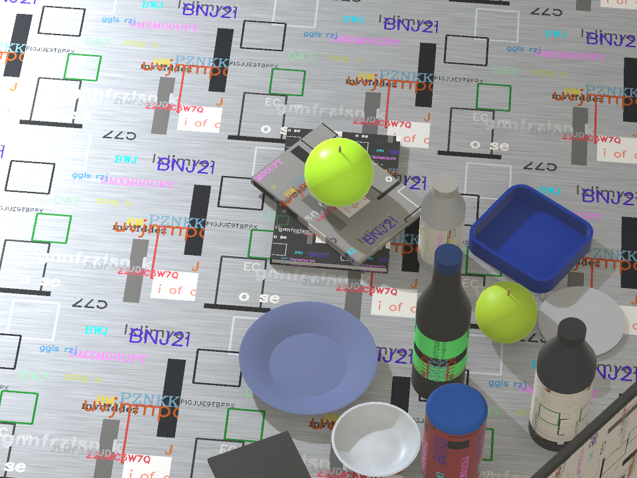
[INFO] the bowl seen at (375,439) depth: 9 ft.
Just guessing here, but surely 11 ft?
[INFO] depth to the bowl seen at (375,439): 9 ft.
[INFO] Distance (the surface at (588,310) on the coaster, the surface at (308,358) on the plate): 1 ft.
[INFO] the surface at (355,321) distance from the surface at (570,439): 1 ft.
